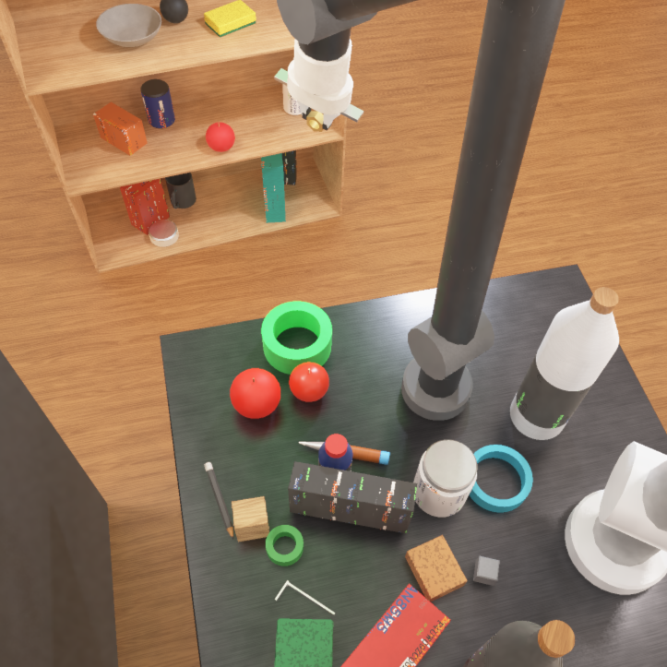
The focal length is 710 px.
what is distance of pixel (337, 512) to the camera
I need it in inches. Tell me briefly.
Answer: Depth: 38.3 in.
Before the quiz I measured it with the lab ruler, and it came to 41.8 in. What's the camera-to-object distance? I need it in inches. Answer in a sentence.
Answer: That's 41.8 in.
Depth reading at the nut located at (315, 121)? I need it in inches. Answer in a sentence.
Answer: That's 44.4 in.
